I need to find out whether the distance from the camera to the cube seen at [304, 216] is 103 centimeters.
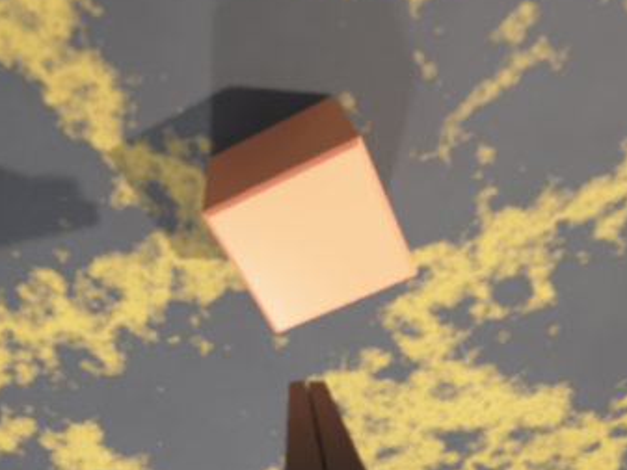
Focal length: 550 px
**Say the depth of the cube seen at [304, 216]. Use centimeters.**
The camera is 13.3 centimeters from the cube seen at [304, 216].

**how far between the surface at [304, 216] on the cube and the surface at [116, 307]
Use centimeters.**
9 centimeters or so.

